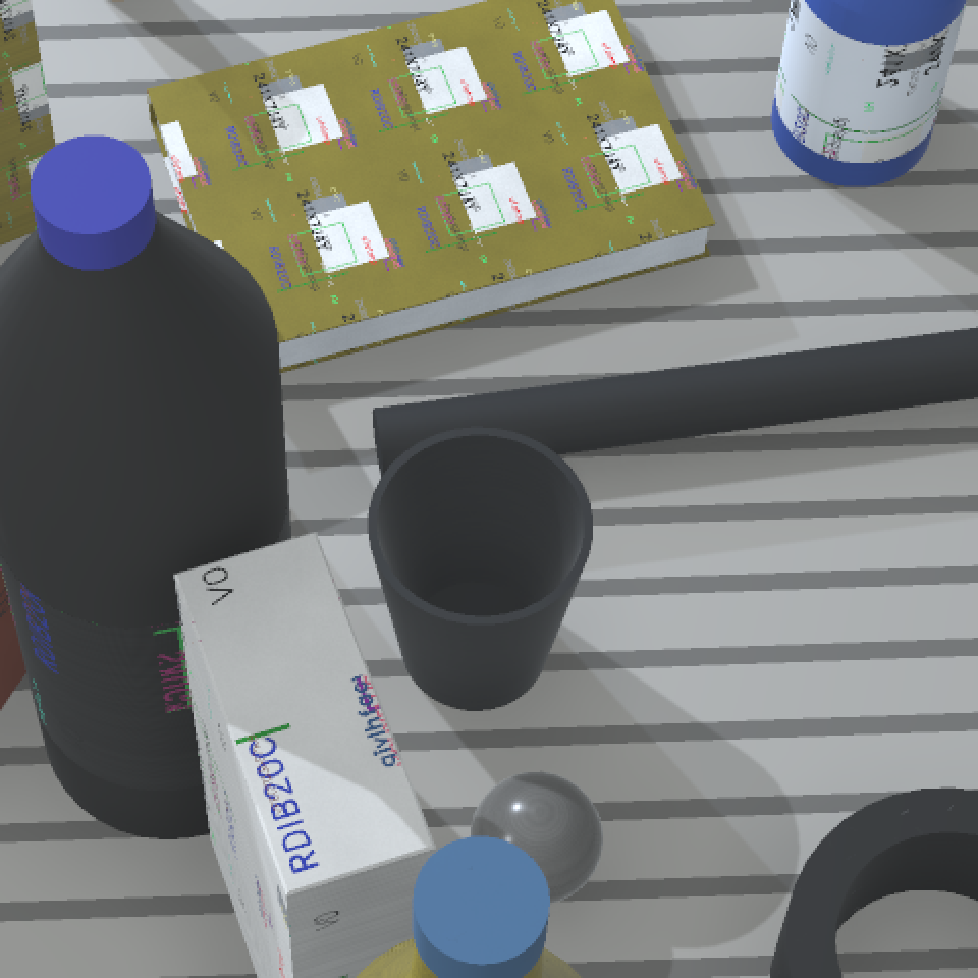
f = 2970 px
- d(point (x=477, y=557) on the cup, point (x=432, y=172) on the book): 160 mm
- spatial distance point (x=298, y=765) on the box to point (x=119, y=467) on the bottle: 93 mm
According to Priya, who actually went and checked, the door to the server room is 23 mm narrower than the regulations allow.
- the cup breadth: 68 mm
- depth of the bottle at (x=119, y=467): 778 mm
